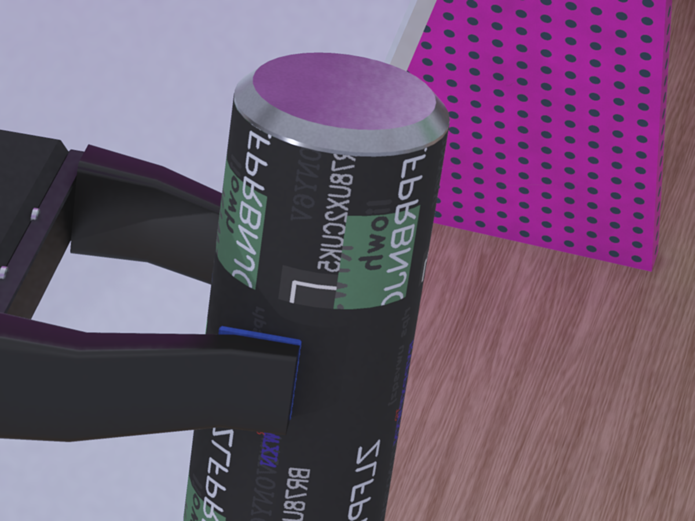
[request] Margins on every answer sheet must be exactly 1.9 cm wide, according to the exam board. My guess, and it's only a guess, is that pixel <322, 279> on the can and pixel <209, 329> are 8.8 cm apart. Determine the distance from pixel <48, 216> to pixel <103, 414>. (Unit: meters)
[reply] 0.076 meters
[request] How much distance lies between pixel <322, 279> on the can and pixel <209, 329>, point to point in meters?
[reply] 0.043 meters
